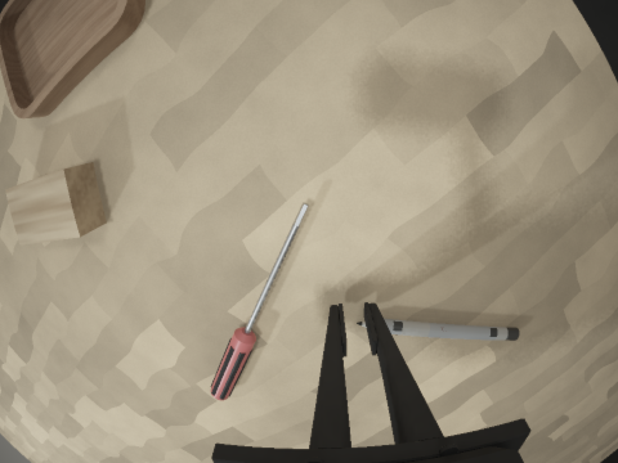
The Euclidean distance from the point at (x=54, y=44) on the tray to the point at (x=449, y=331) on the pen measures 26 centimeters.
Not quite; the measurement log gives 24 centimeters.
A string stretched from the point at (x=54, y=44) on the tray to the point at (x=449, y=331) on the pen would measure 24 centimeters.
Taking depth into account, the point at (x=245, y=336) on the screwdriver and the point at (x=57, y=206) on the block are 11 centimeters apart.
